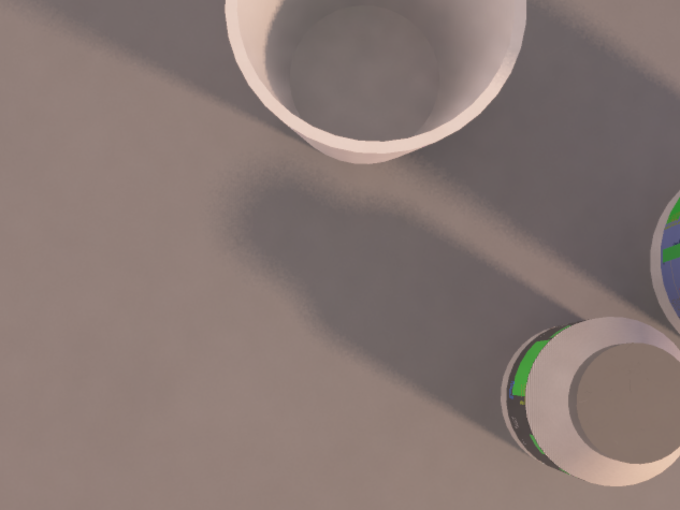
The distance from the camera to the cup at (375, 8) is 48.9 centimeters.
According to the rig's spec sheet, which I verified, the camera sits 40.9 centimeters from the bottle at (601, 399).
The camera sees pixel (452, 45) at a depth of 48.9 centimeters.
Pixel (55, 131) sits 51.6 centimeters from the camera.
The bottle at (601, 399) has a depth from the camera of 40.9 centimeters.
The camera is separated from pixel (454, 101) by 46.5 centimeters.
